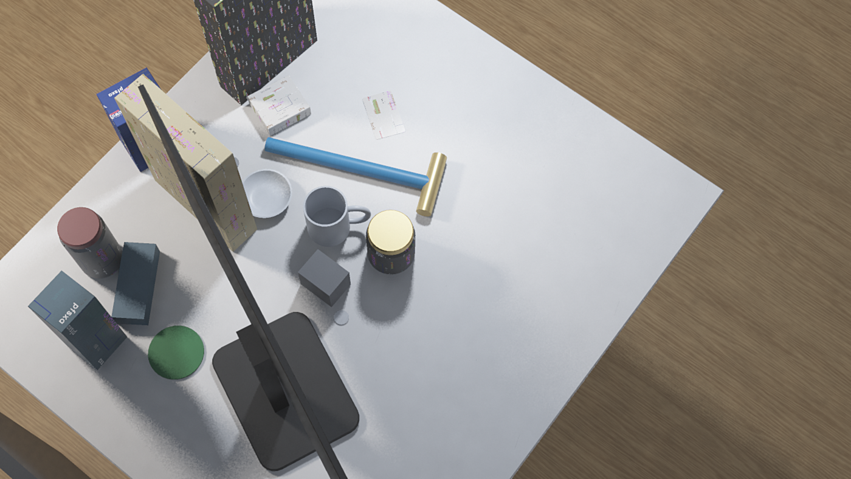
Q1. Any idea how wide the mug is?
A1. About 8cm.

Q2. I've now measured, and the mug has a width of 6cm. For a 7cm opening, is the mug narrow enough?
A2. Yep.

